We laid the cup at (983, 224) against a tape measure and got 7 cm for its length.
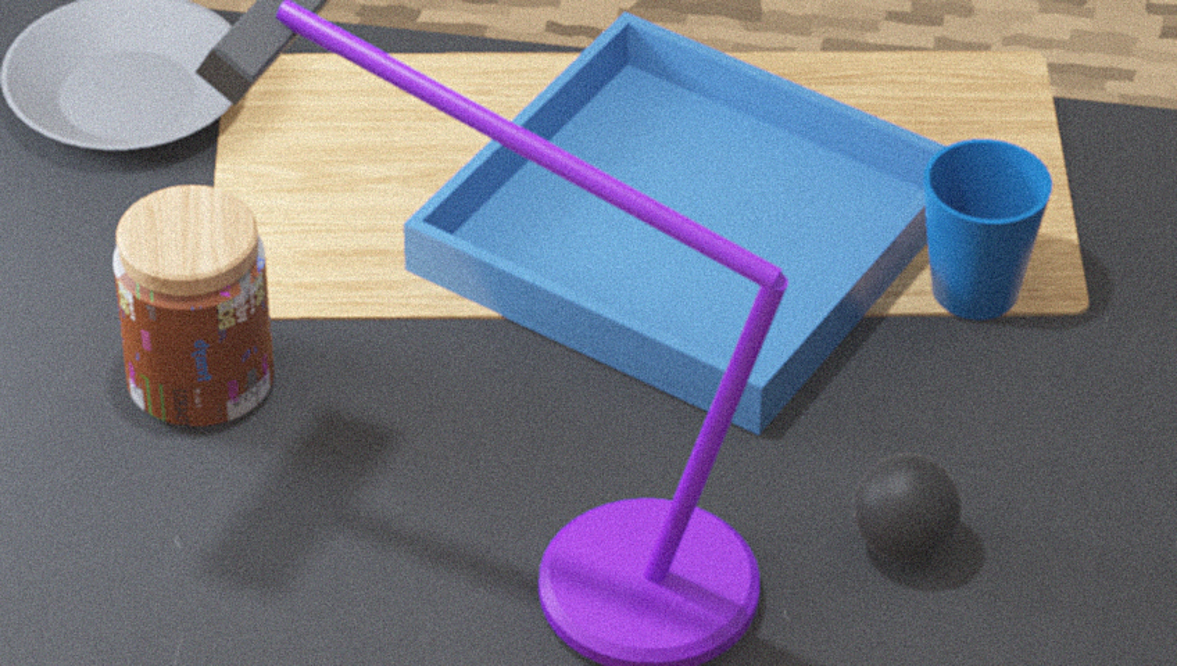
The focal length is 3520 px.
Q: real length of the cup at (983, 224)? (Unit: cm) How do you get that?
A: Physical size = 7.0 cm, as given
So the length is 7.0 cm.
